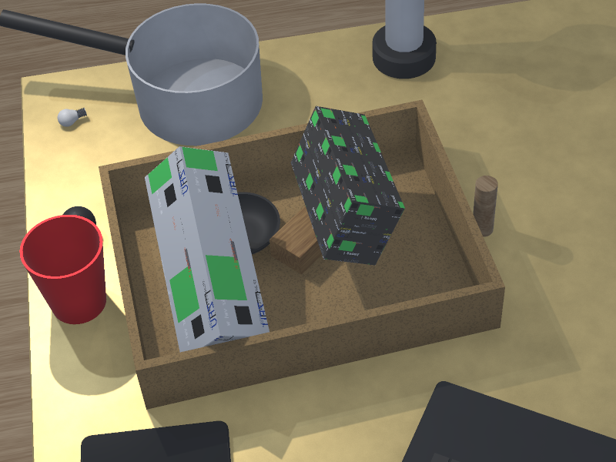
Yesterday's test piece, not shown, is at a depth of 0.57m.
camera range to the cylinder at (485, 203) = 1.41m
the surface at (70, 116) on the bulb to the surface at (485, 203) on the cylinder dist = 0.56m
